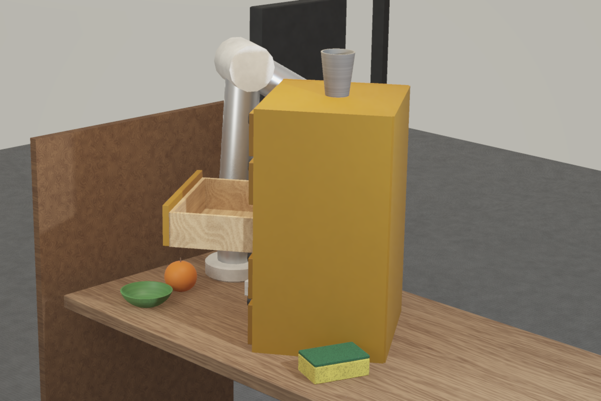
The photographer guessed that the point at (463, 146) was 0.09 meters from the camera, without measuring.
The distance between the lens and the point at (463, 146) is 7.87 meters.
